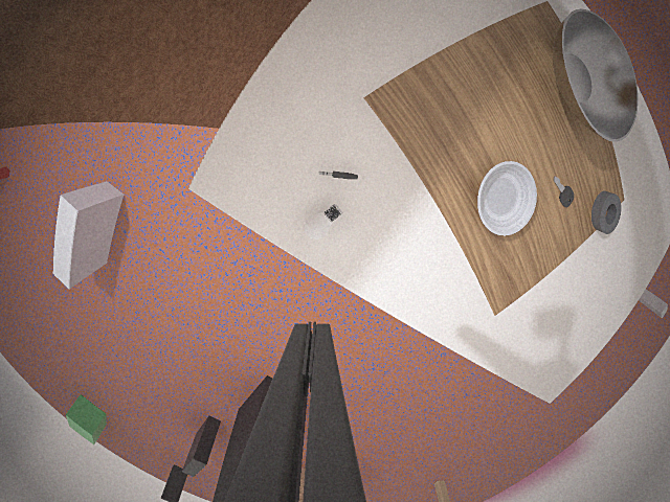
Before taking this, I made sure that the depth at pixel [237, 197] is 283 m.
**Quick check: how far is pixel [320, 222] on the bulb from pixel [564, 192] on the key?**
318 millimeters

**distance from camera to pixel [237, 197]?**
About 283 millimeters, going by the photo. Is 283 m a typo?

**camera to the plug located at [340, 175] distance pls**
270 millimeters

